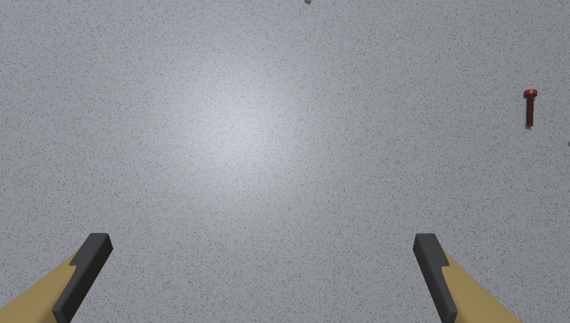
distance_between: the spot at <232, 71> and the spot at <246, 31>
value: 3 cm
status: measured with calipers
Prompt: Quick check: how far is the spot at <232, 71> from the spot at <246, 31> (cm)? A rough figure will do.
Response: 3 cm

